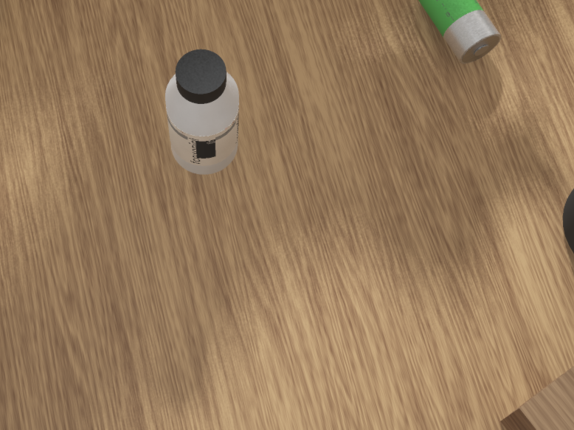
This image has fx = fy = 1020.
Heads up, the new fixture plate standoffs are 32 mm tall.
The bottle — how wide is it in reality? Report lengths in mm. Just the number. 44
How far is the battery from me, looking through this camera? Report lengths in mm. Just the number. 702
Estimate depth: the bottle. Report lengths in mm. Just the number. 612
